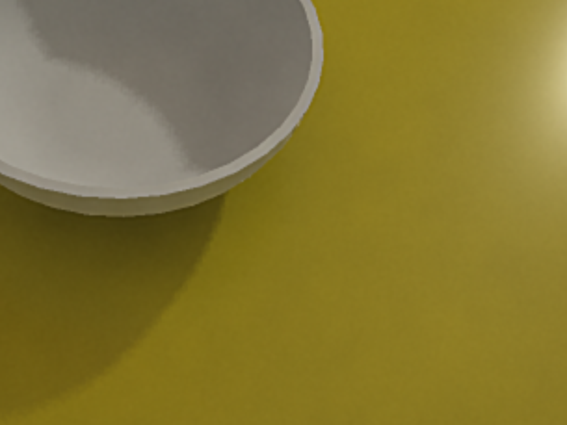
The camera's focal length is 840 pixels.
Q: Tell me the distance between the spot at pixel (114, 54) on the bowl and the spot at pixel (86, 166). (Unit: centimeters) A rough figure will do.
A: My estimate is 4 cm.
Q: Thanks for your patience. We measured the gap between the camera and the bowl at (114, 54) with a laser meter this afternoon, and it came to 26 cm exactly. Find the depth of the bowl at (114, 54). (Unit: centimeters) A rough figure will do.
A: The answer is 26 cm.
